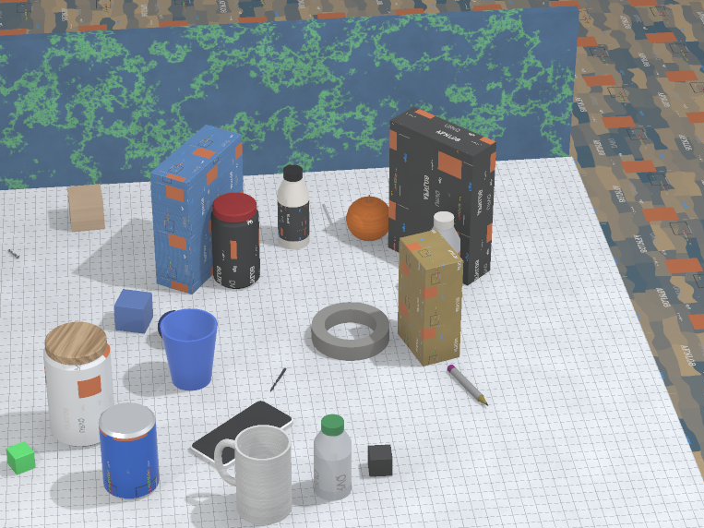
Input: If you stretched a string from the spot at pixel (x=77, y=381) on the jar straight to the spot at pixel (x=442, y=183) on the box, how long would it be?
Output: 0.66 meters.
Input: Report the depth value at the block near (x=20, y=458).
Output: 2.77 meters.
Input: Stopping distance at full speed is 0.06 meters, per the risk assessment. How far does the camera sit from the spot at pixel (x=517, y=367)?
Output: 2.98 meters.
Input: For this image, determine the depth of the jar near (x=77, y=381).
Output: 2.76 meters.
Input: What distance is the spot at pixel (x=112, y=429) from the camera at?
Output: 2.68 meters.
